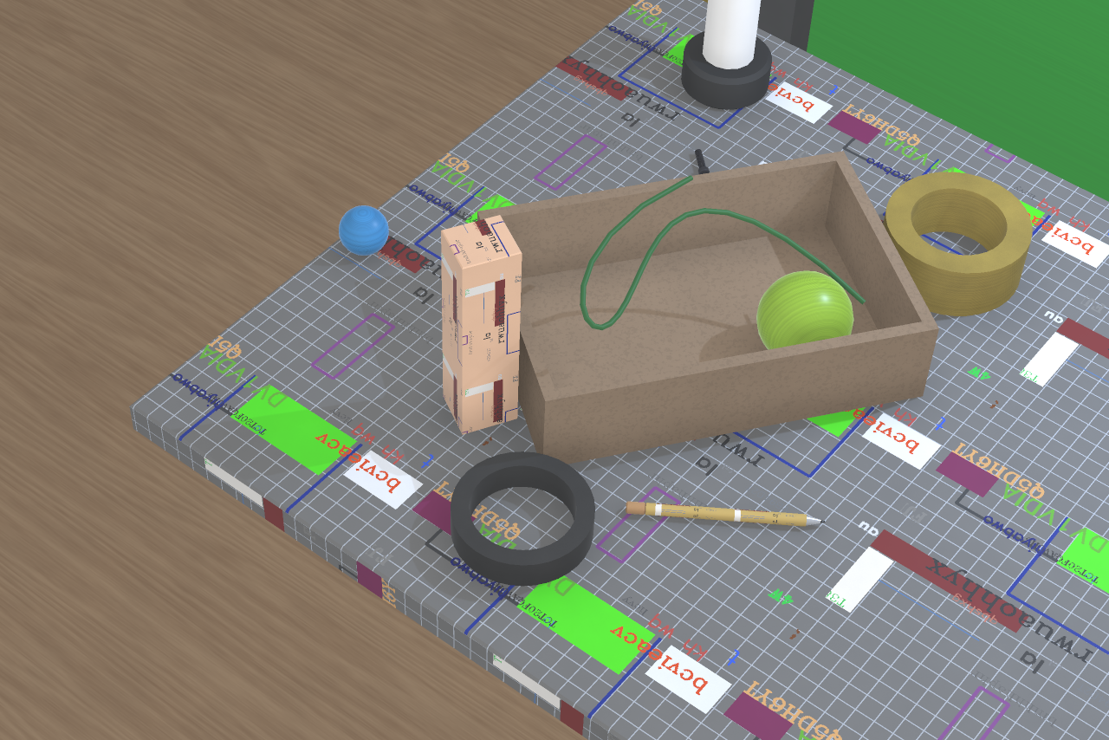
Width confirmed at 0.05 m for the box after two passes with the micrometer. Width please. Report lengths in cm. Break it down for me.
Actual size = 5.0 cm (as stated)
Answer: 5.0 cm
